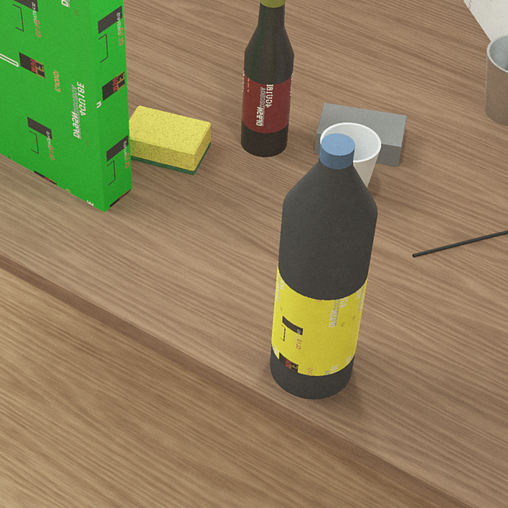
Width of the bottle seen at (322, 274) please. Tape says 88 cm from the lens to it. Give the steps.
Distance ~ 88.0 cm (given)
Opposite edges: (278, 259), (367, 273)
Span in the image = sqrt((367 - 278)**2 + (273 - 259)**2) = 90 px
Focal length ~ 1160 px
Physical span = distance * span in the image / focal length = 88.0 * 90 / 1160 = 6.8 cm
